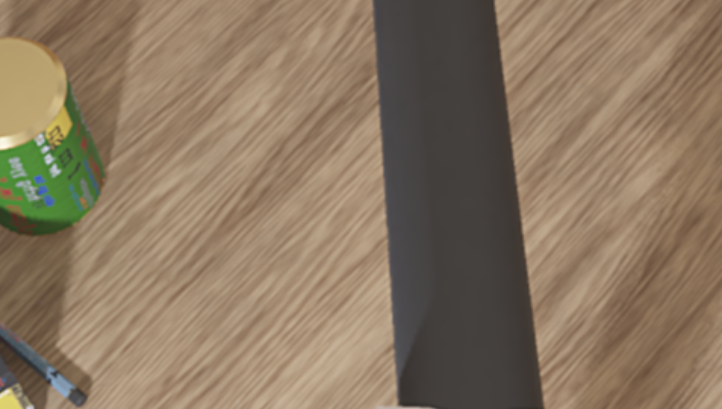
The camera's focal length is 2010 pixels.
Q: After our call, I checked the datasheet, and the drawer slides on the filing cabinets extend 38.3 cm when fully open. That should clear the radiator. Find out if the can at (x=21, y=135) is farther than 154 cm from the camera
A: no
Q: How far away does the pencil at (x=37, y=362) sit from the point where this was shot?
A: 114.6 cm
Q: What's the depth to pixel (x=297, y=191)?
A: 119.4 cm
